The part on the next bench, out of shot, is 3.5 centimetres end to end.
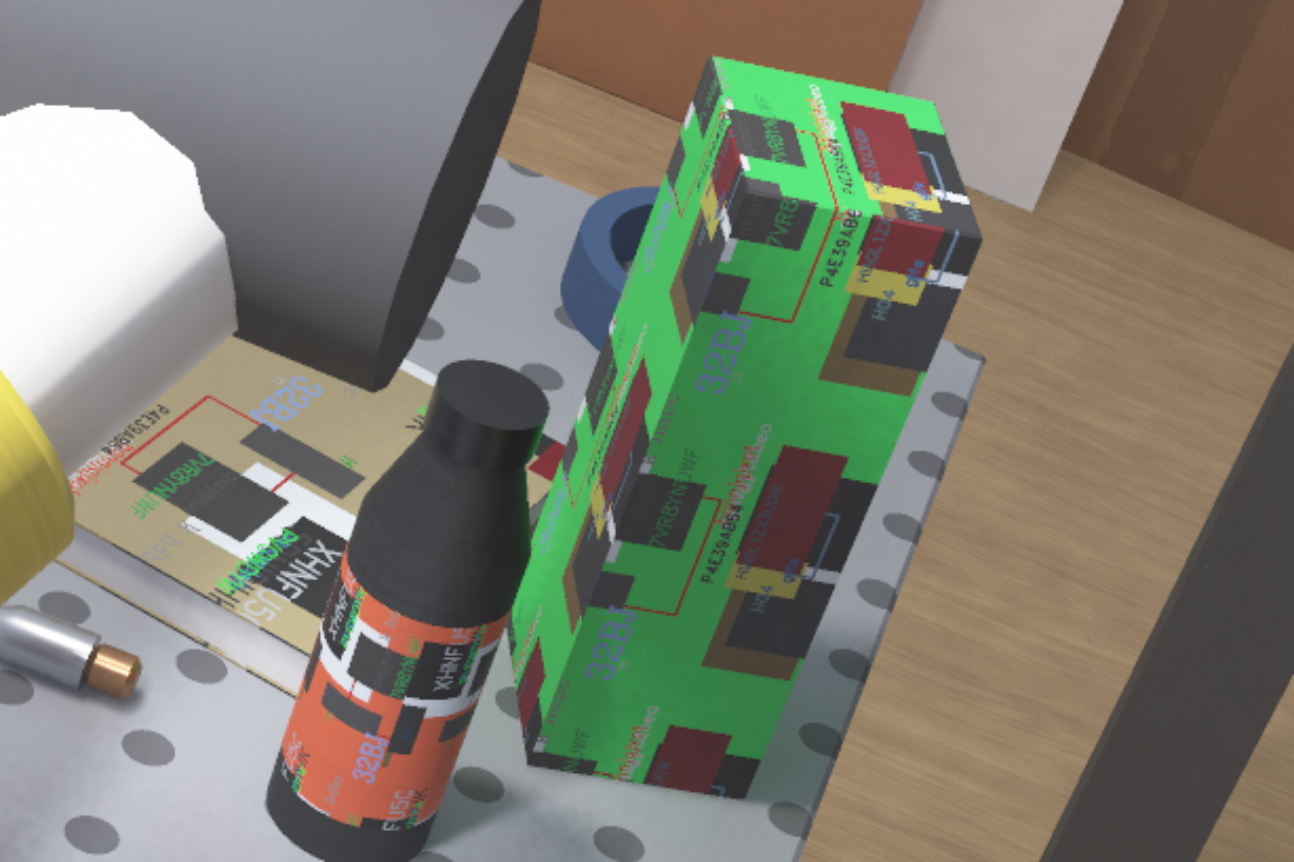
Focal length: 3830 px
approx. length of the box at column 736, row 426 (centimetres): 21
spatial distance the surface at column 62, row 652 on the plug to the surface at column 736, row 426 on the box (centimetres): 19.6
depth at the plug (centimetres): 105.9
